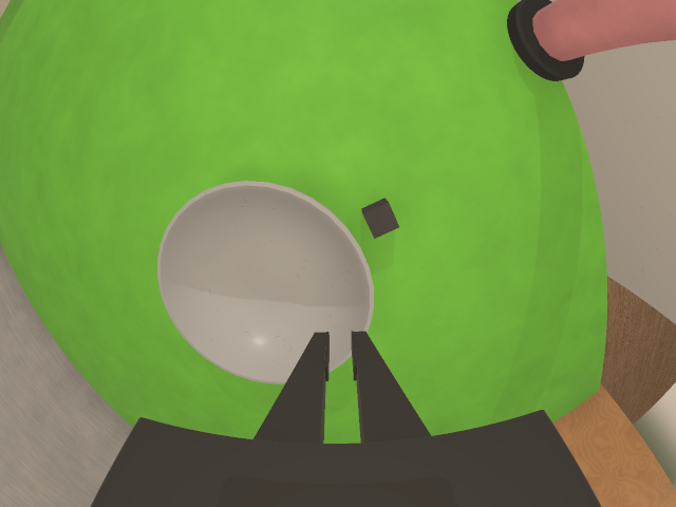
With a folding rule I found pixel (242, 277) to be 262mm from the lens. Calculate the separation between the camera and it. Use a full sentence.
The depth of pixel (242, 277) is 262mm.
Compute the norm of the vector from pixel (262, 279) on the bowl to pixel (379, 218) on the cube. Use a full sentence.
A straight line from pixel (262, 279) on the bowl to pixel (379, 218) on the cube would be 125mm long.
